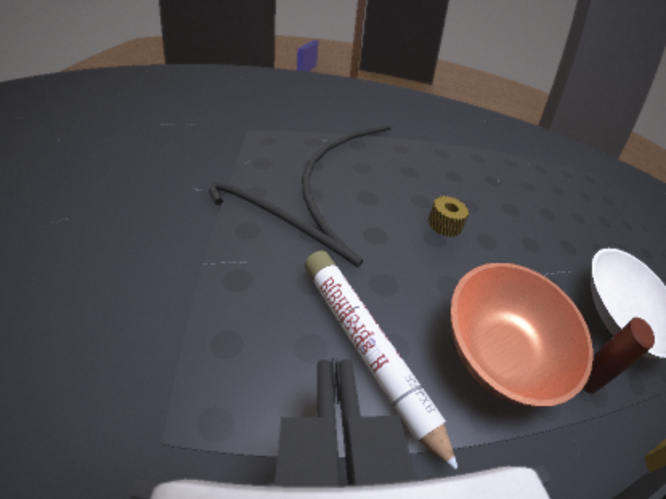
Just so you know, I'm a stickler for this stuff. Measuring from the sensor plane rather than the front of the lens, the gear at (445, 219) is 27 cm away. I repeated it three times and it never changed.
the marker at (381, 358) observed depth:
17.9 cm
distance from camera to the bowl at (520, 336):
20.9 cm
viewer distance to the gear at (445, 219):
27 cm
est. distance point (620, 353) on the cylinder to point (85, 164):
51.5 cm
